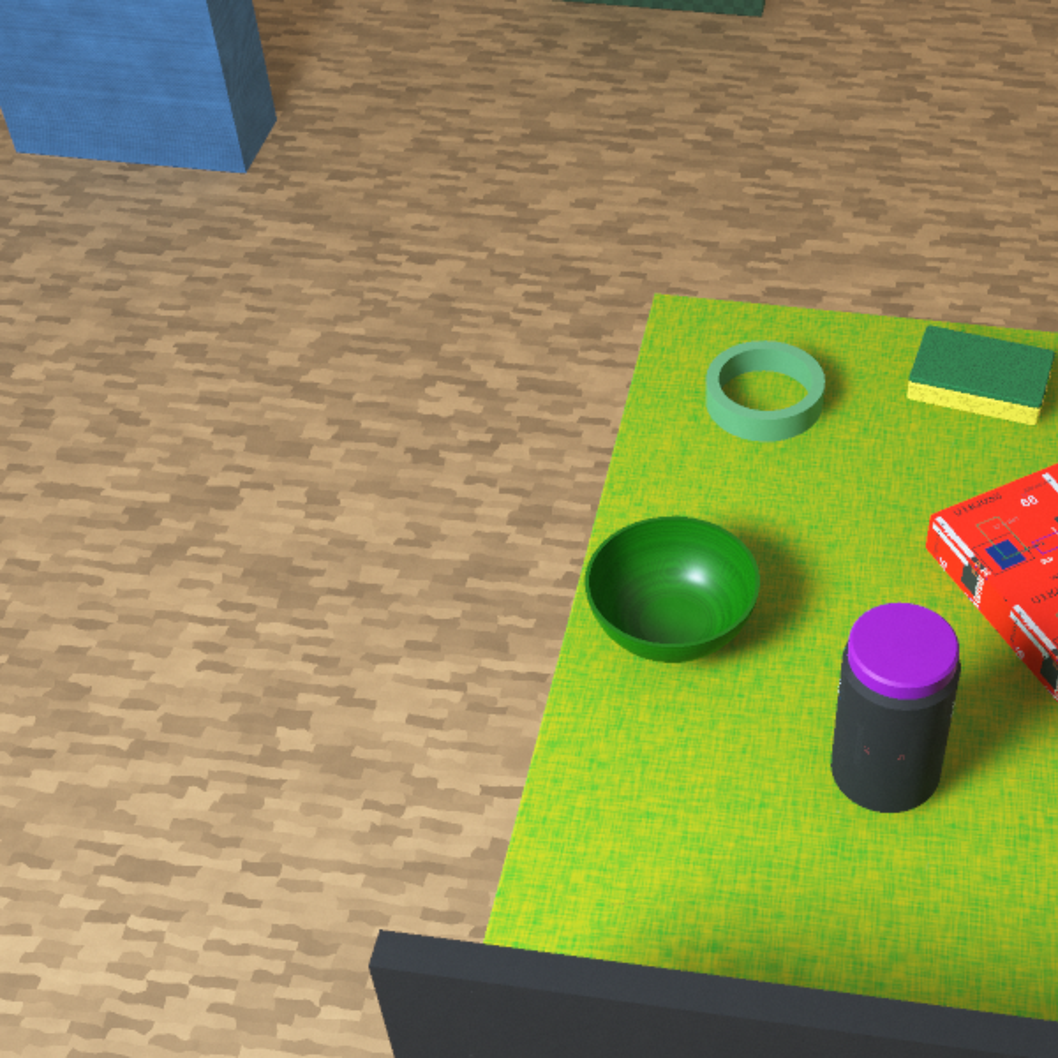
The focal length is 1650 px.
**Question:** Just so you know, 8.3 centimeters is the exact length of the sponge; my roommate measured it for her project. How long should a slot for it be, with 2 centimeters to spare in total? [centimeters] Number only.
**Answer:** 10.3

